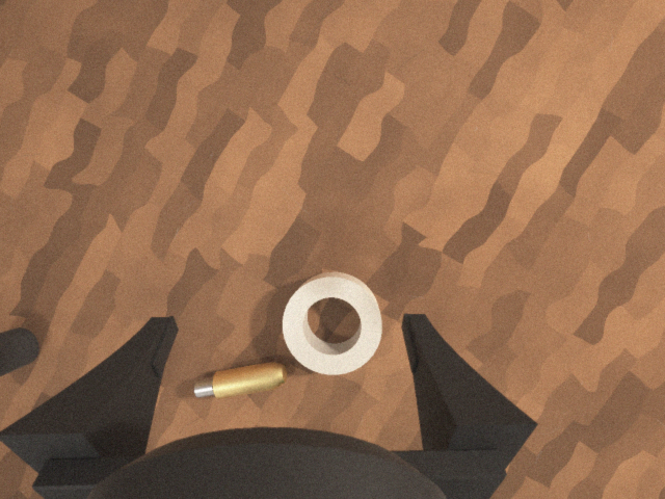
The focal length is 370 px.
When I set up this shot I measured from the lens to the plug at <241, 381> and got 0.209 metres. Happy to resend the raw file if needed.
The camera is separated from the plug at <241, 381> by 0.209 metres.
